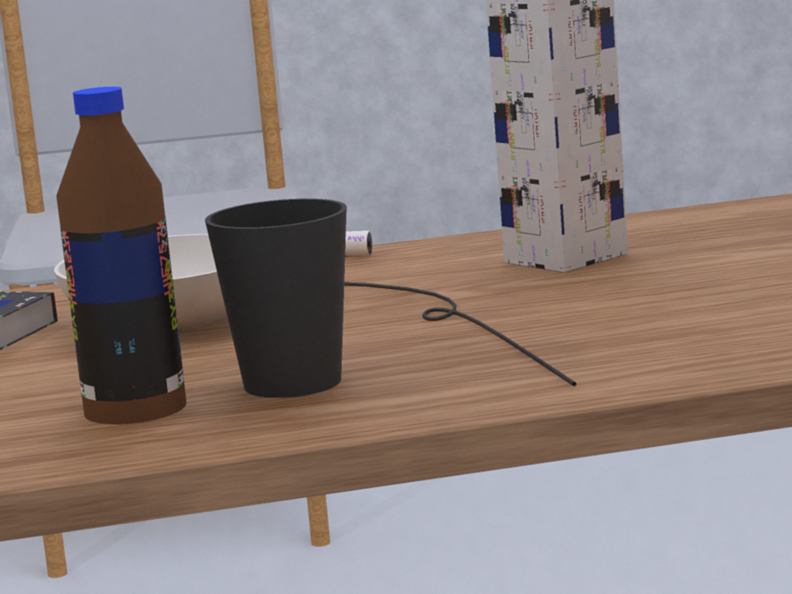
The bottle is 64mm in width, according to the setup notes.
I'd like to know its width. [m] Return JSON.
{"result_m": 0.064}
